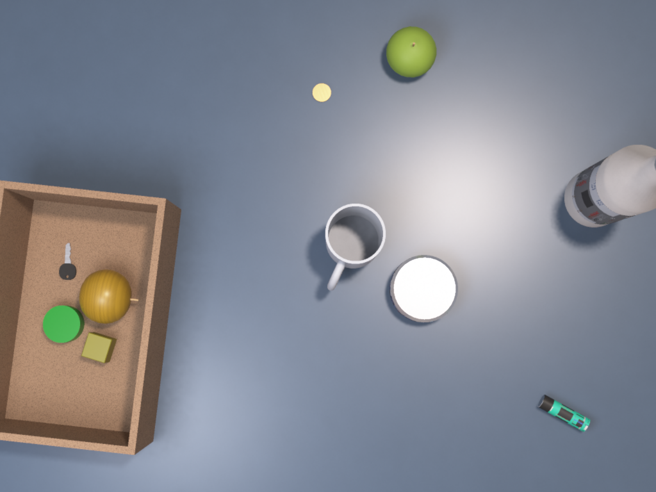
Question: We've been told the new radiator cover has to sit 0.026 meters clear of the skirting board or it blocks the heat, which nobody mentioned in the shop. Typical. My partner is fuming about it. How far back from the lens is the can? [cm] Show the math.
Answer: True span ≈ 8.5 cm
Opposite edges: (389, 288), (457, 288)
Span in the image = 457 − 389 = 68 px
Focal length ≈ 980 px
Distance from the camera = focal length × true span / span in the image = 980 × 8.5 / 68 = 122.5 cm
